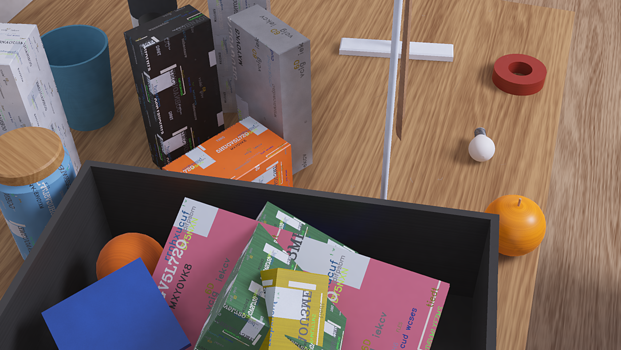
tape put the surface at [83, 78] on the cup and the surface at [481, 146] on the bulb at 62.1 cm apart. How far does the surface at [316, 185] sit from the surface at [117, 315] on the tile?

41.9 cm

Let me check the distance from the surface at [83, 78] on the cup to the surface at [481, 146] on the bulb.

62.1 cm

